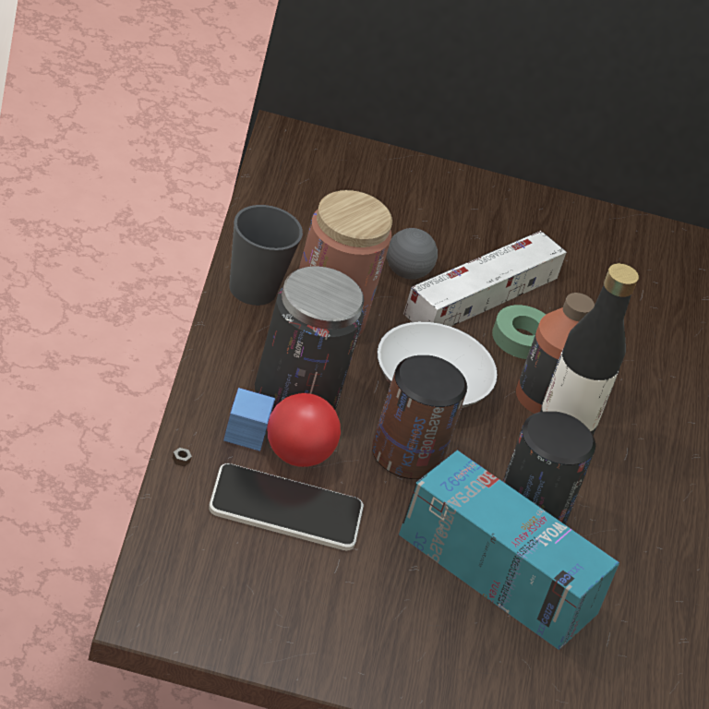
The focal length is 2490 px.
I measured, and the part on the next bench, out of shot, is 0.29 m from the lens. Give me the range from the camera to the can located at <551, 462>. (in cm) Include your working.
Physical size ≈ 7.2 cm
Endpoints: (514, 449), (584, 476)
Size in pixels = √((584 − 514)² + (476 − 449)²) = 75 px
Depth = focal length × physical size ÷ size in pixels = 2490 × 7.2 ÷ 75 = 239.0 cm
